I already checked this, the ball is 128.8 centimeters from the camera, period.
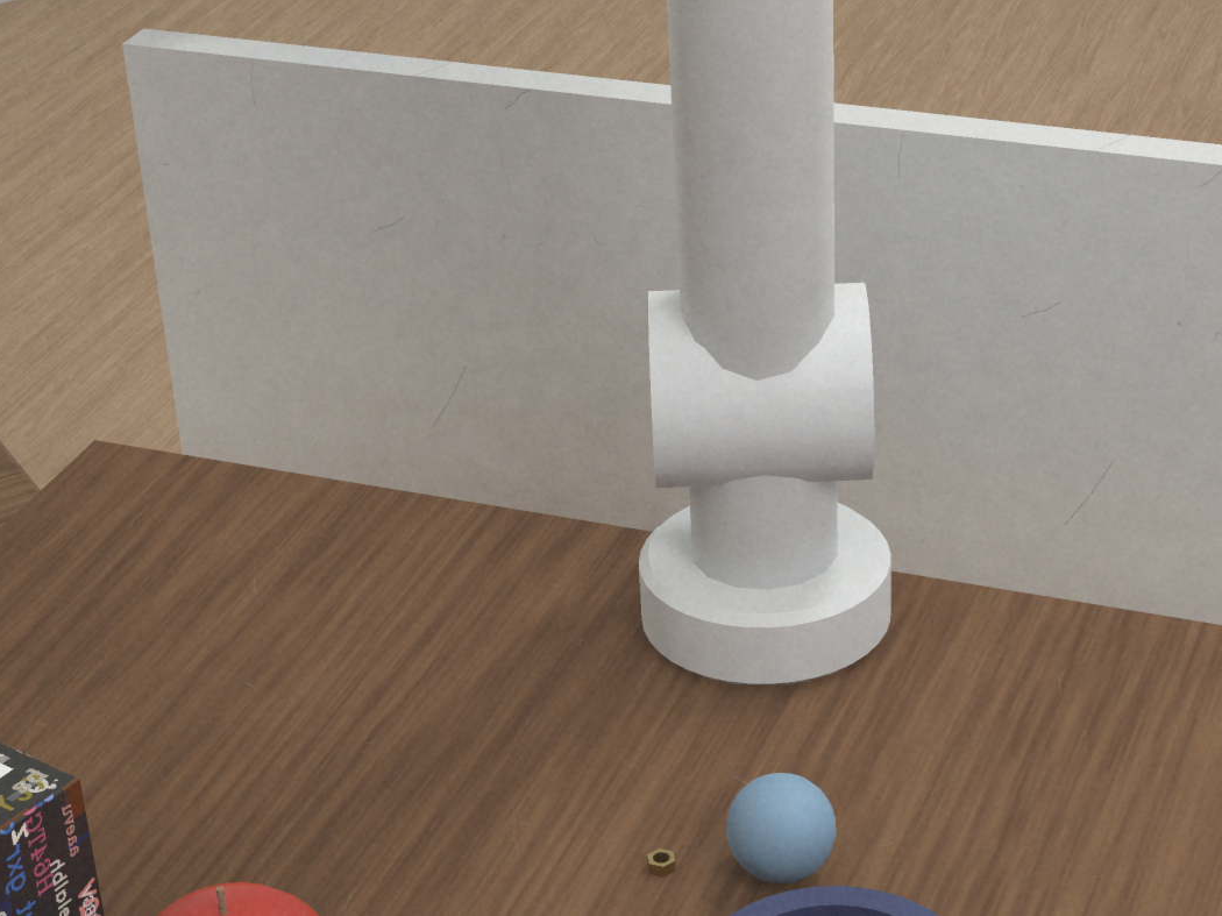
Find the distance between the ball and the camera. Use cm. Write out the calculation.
Distance ≈ 128.8 cm (your figure)
There's nothing to calculate: the depth is 128.8 cm.
